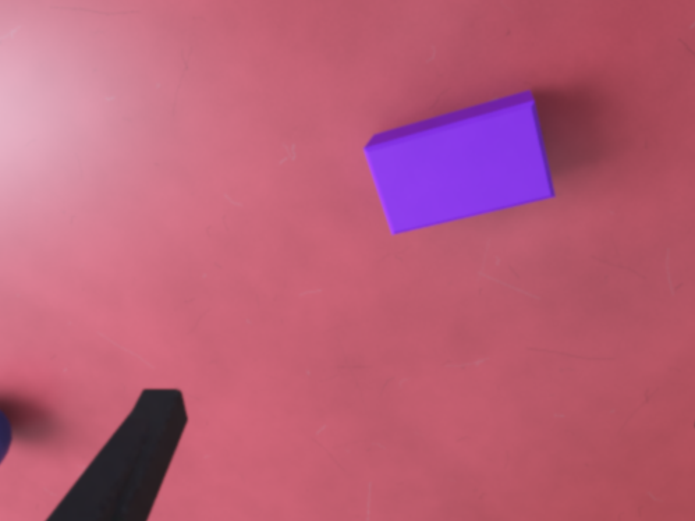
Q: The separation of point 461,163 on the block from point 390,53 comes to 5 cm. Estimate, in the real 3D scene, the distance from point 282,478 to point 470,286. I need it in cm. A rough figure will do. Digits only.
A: 16
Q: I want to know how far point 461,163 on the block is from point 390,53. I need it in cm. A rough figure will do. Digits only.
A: 5
